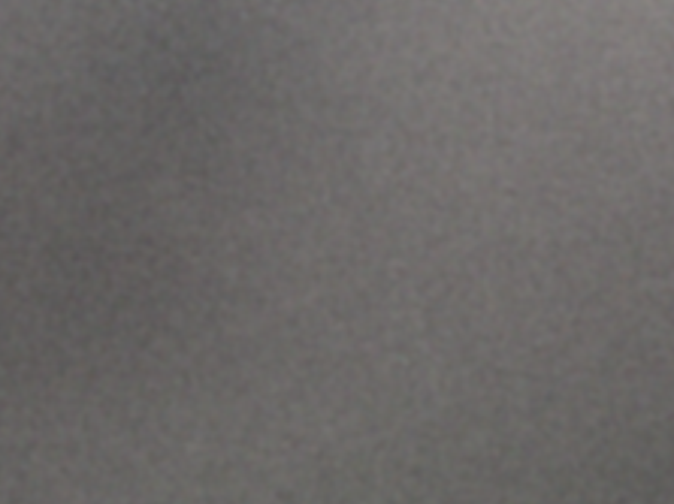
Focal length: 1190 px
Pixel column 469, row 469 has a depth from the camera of 6 inches.
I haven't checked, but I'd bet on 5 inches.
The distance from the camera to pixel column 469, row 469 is 6 inches.
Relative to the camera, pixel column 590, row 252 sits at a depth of 5 inches.
